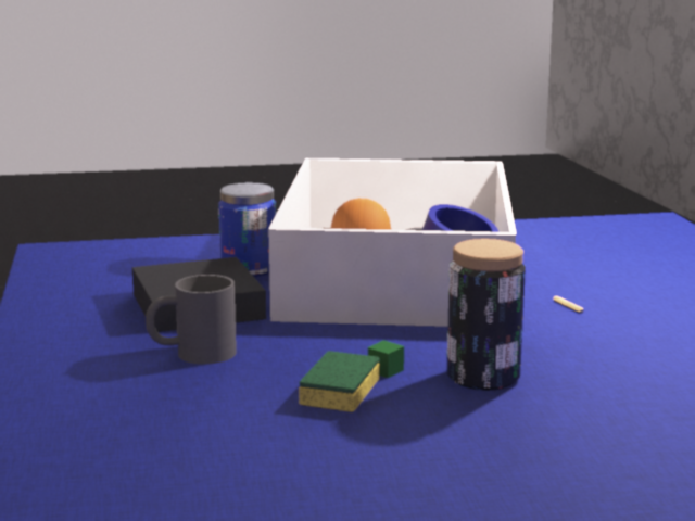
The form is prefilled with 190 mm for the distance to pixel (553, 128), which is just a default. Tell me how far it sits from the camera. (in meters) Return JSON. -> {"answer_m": 6.471}
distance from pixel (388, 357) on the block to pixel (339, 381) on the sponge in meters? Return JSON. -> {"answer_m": 0.089}
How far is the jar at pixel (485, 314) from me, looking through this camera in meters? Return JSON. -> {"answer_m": 1.248}
